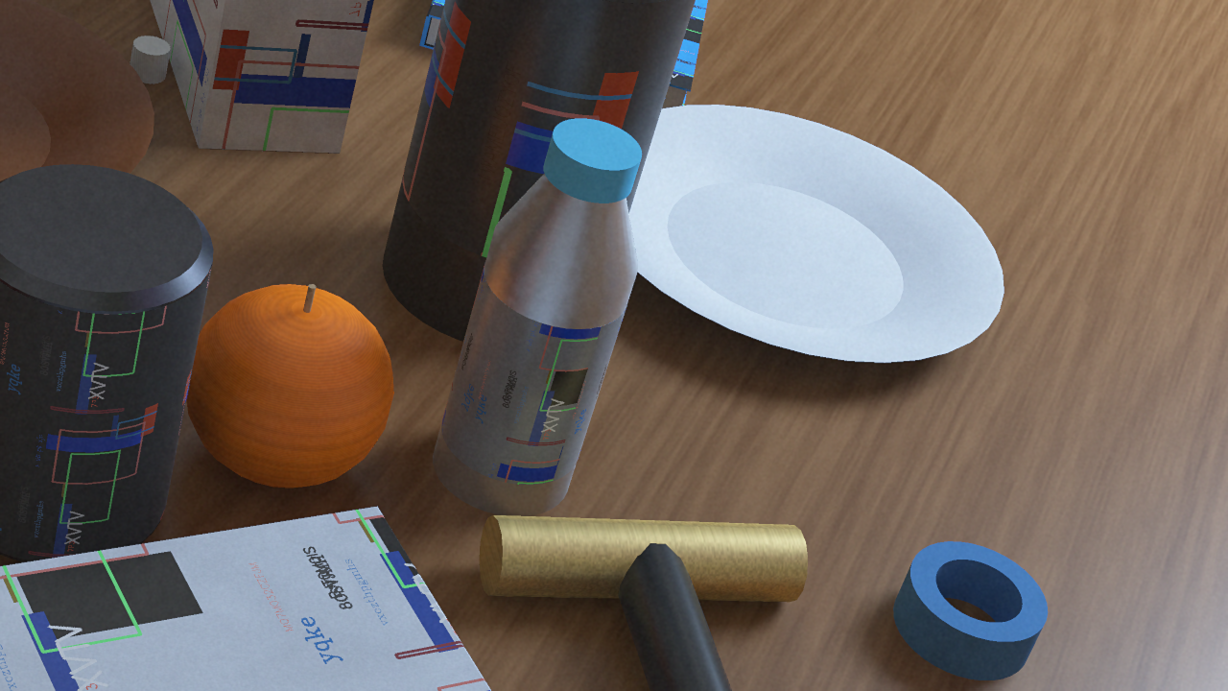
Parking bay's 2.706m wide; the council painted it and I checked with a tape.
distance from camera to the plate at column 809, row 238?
1.031m.

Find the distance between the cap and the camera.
0.995m.

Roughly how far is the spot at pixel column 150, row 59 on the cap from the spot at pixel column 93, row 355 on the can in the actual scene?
0.314m.

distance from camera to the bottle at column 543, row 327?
0.791m.

